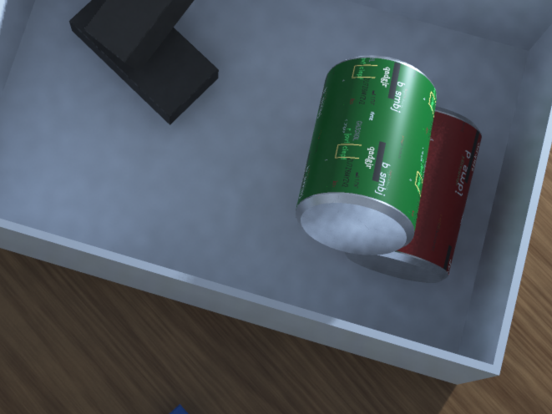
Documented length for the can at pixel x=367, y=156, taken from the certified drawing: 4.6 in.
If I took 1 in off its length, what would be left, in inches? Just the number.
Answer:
3.6
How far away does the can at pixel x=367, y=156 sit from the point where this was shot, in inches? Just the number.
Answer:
26.1
